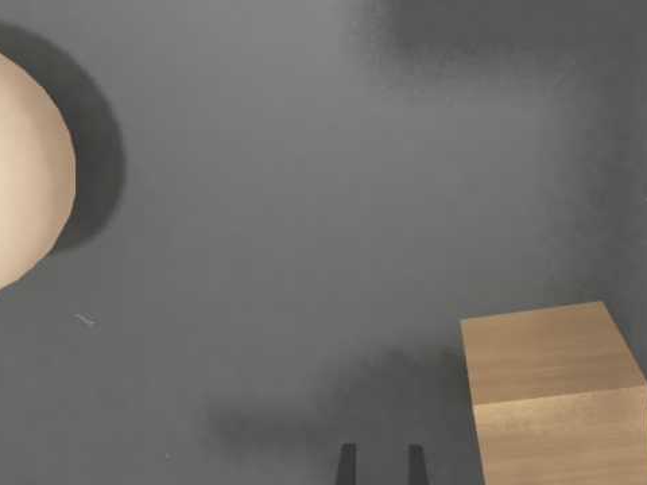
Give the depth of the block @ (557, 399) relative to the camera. Roughly 5.3 inches
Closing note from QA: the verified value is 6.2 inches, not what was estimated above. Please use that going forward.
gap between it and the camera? 6.2 inches
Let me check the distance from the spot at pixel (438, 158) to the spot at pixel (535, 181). Roughly 1.1 inches
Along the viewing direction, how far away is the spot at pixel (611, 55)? Roughly 6.4 inches
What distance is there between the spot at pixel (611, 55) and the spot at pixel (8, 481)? Roughly 9.9 inches
